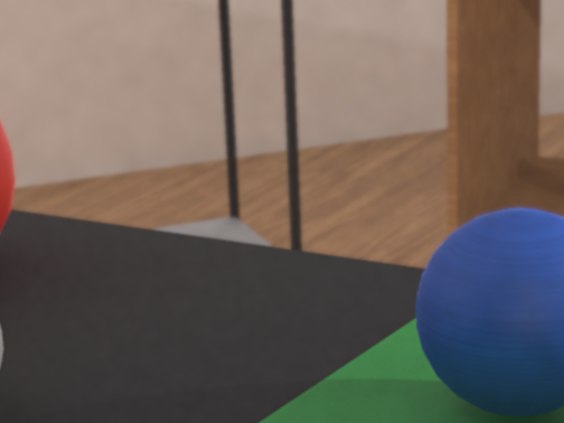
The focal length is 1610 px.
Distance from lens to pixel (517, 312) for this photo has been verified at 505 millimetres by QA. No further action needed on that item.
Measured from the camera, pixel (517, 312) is 505 millimetres away.
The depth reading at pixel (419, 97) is 4164 millimetres.
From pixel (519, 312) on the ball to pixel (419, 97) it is 3684 millimetres.
